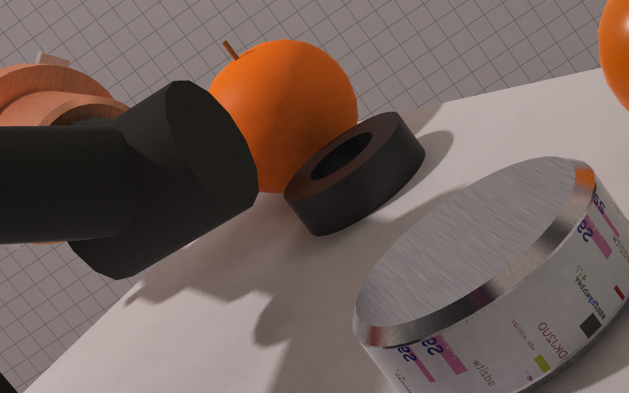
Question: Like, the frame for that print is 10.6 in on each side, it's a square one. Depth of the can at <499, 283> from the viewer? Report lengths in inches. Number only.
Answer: 17.6

